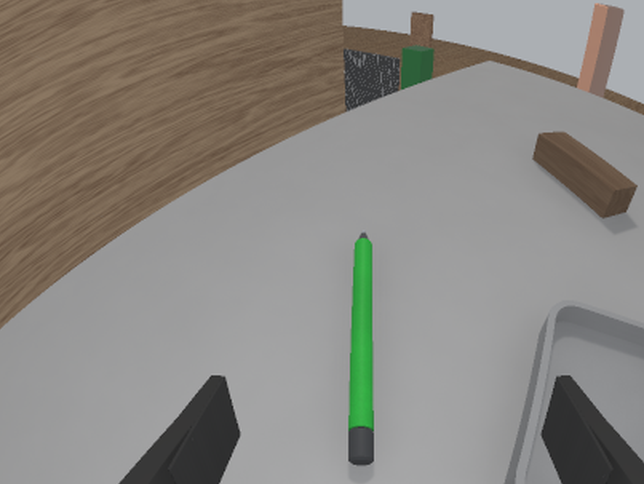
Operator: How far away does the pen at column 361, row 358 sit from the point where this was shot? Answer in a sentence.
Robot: The camera is separated from the pen at column 361, row 358 by 15.5 cm.
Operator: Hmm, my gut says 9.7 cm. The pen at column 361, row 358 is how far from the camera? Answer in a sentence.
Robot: The pen at column 361, row 358 is at a depth of 15.5 cm.
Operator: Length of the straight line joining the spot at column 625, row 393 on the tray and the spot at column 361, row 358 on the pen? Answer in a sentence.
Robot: The vector from the spot at column 625, row 393 on the tray to the spot at column 361, row 358 on the pen has a length of 12.2 cm.
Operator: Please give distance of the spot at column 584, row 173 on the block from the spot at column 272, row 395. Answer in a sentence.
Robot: The 3D distance between the spot at column 584, row 173 on the block and the spot at column 272, row 395 comes to 25 cm.
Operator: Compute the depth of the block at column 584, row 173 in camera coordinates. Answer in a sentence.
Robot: The block at column 584, row 173 is at a depth of 23.4 cm.
